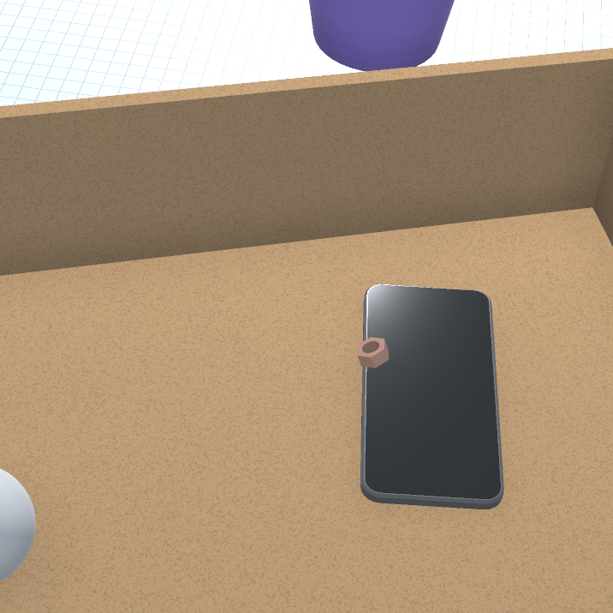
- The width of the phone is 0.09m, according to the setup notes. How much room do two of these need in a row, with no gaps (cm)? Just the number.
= 18
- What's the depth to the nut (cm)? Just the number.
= 90.1
